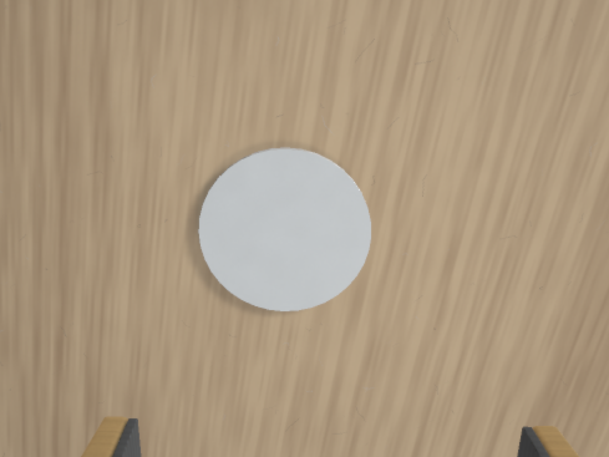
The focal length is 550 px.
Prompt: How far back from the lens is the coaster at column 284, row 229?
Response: 272 millimeters

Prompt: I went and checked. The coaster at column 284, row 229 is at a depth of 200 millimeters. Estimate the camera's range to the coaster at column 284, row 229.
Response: 200 millimeters

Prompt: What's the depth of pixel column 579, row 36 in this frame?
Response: 181 millimeters

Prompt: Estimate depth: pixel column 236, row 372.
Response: 224 millimeters

